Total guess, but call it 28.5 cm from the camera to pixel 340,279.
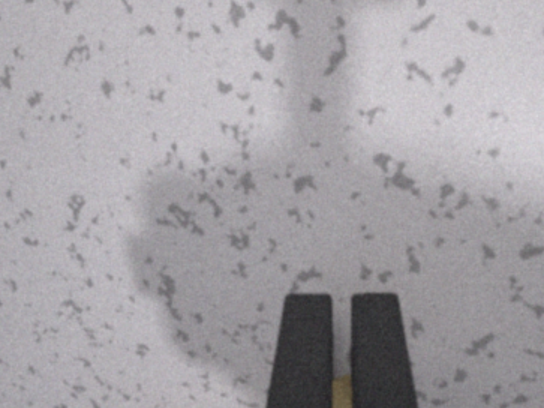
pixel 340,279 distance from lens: 10.5 cm
